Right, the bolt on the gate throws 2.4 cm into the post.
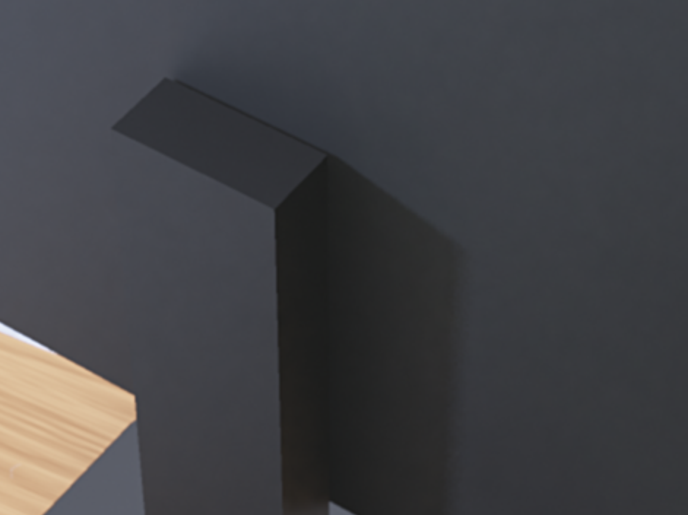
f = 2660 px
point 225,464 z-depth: 80.6 cm
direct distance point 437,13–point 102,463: 37.7 cm
